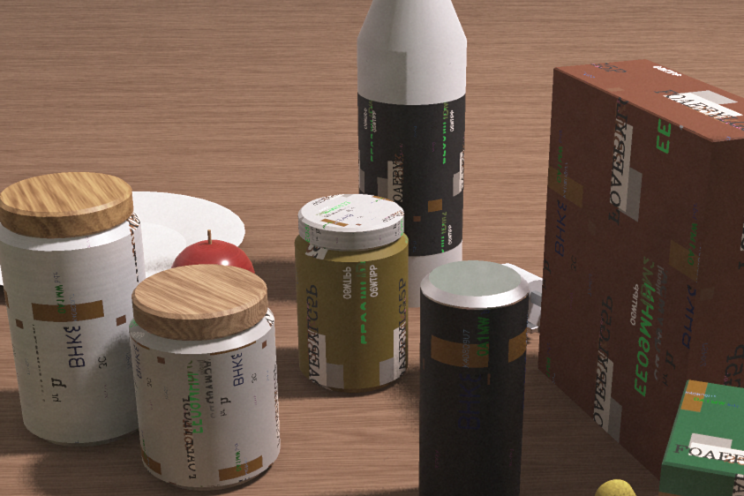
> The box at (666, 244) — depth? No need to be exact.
25 inches.
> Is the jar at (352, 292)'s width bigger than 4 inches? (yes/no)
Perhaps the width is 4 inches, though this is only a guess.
No
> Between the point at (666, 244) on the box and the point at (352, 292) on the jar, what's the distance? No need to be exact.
Around 8 inches, point to point.
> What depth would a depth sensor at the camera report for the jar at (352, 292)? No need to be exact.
The camera is 29 inches from the jar at (352, 292).
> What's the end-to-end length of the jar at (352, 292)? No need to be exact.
About 5 inches.
